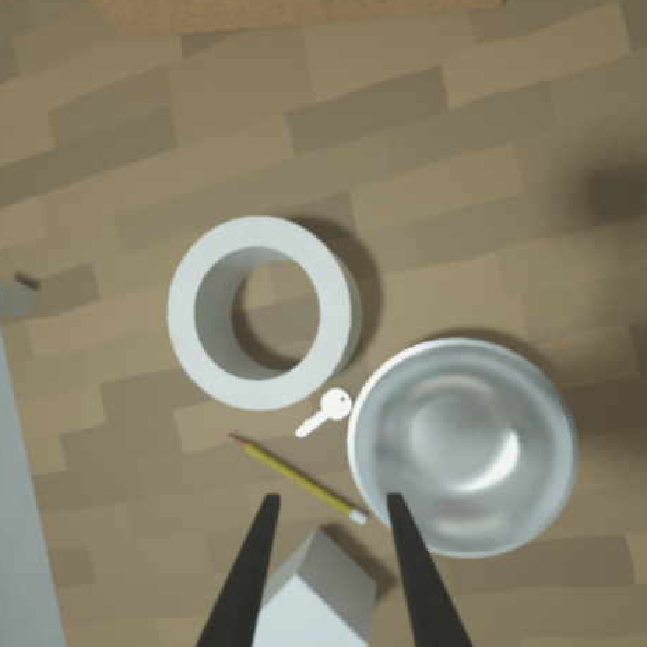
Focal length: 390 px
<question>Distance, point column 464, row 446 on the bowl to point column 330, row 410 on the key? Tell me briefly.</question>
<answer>Roughly 88 millimetres.</answer>
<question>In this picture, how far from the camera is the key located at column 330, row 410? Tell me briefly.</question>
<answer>259 millimetres from the camera.</answer>
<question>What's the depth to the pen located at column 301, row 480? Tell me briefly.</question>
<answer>Close to 260 millimetres.</answer>
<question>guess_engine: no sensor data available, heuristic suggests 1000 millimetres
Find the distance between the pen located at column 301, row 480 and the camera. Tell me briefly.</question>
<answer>It's about 260 millimetres away.</answer>
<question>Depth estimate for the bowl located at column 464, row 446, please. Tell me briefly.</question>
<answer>Close to 239 millimetres.</answer>
